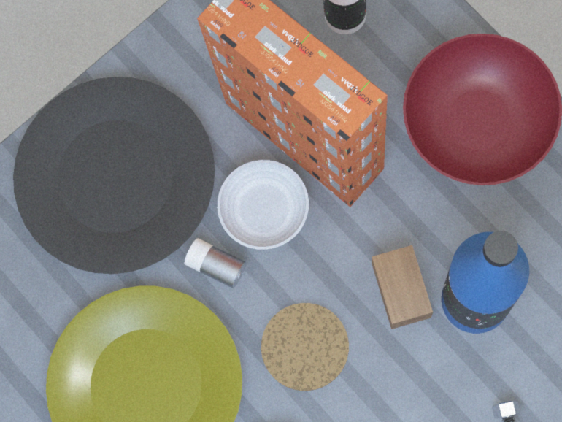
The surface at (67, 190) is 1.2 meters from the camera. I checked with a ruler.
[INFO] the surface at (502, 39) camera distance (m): 1.2
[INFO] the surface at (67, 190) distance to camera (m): 1.2
